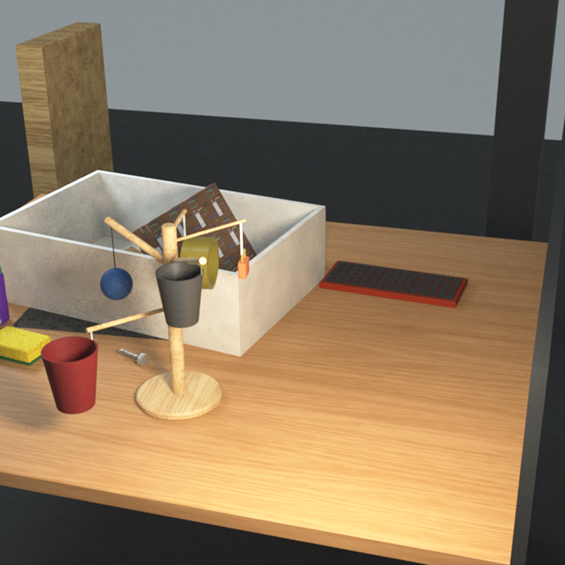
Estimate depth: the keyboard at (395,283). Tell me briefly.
Approximately 7 ft.
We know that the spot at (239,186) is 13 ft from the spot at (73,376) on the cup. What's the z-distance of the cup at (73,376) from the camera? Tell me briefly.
5 ft.
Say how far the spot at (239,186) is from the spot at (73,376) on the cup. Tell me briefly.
13 ft
